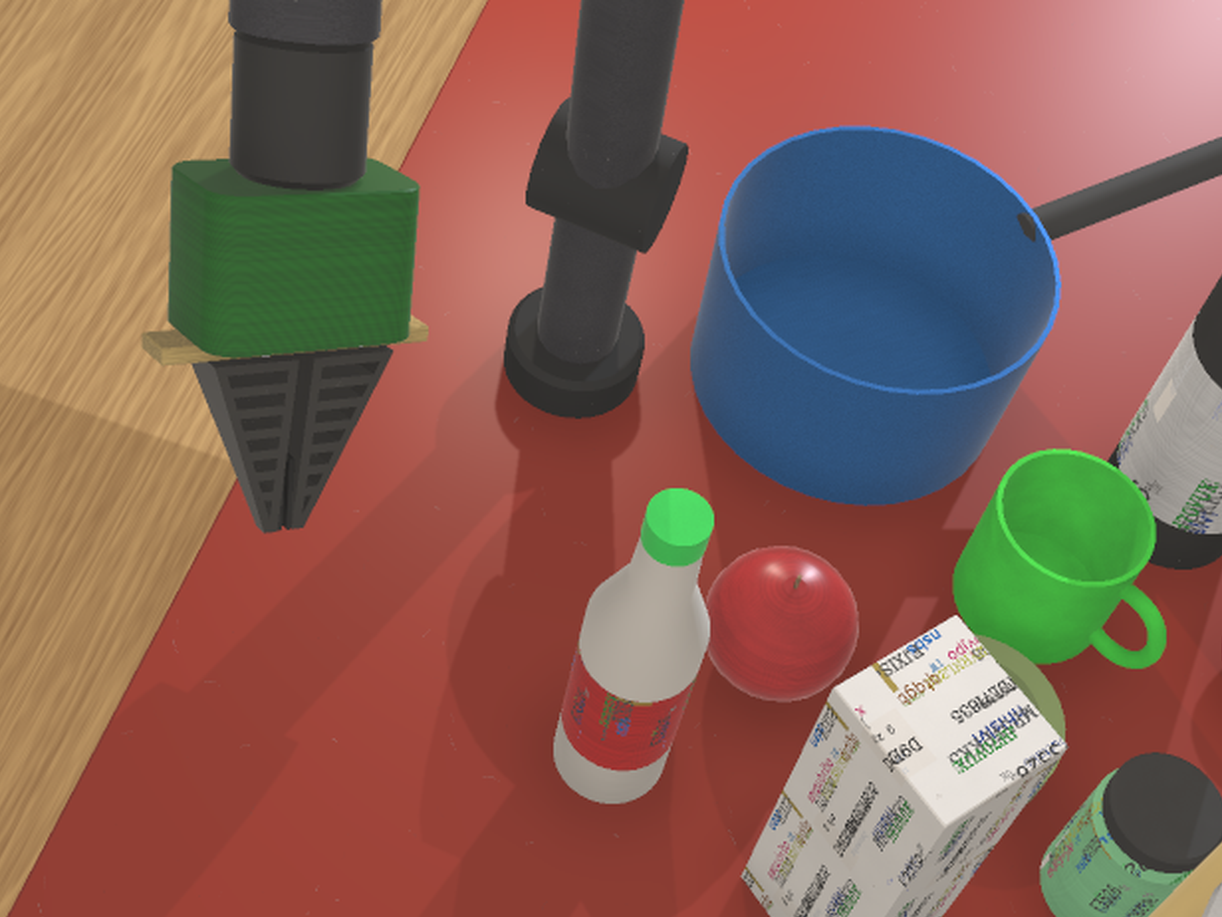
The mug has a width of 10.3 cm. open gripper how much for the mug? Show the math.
Physical size ≈ 10.3 cm (as stated)
So the width is 10.3 cm.
